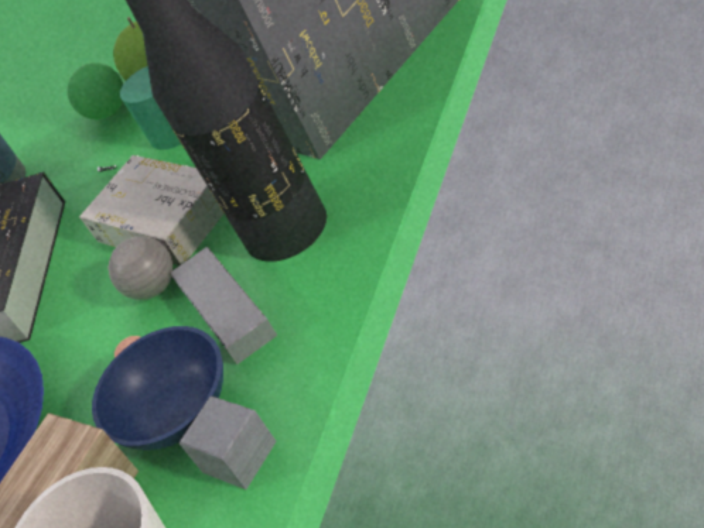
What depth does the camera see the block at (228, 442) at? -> 59.6 centimeters
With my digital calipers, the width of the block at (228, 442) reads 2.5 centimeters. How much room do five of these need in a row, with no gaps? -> 12.5 centimeters
